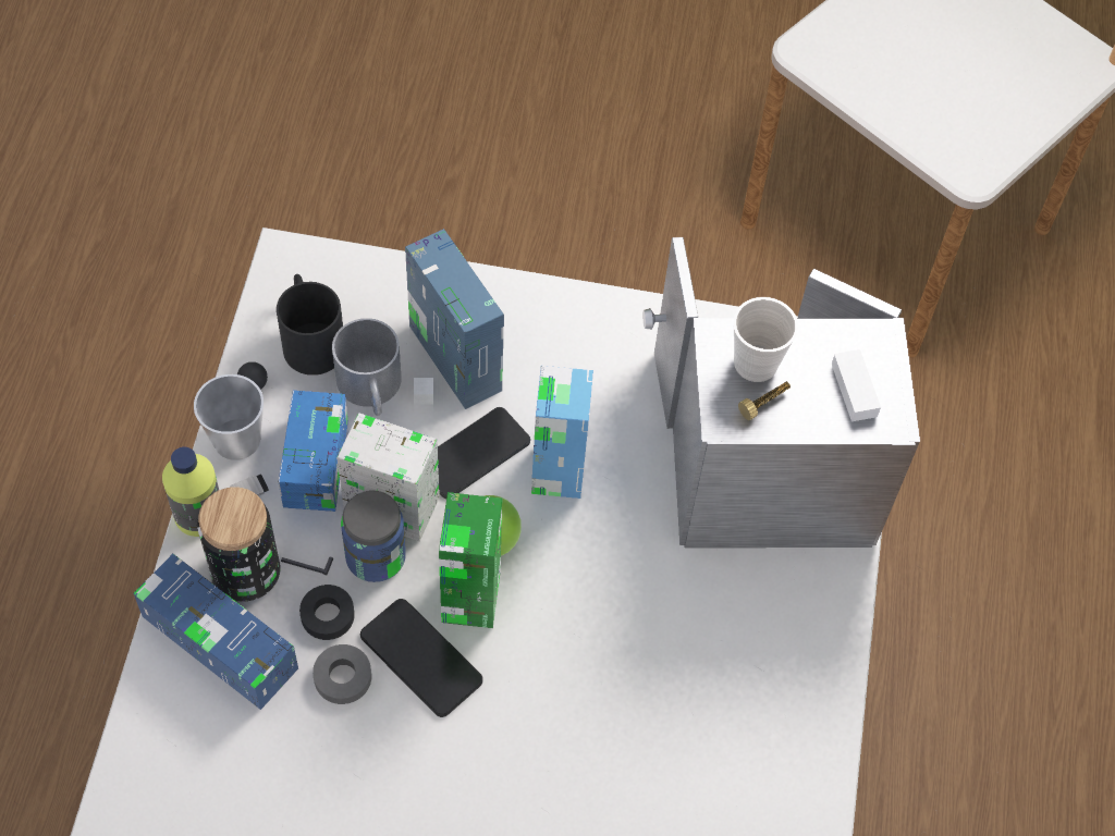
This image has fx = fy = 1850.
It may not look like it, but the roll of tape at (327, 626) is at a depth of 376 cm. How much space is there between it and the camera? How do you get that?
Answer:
Depth ≈ 376.0 cm (as stated)
No estimate is needed, so the answer is 376.0 cm.
